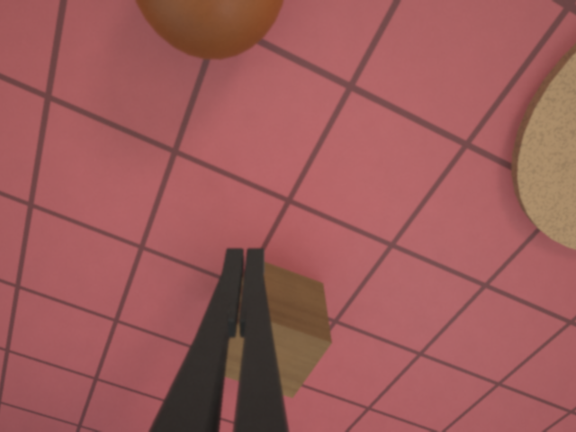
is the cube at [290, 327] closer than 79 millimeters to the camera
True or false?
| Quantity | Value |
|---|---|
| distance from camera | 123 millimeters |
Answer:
False.
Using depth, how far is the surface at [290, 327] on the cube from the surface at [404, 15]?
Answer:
Approximately 100 millimeters.
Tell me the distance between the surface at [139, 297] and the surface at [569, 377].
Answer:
Approximately 198 millimeters.
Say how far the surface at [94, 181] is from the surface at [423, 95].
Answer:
Approximately 115 millimeters.
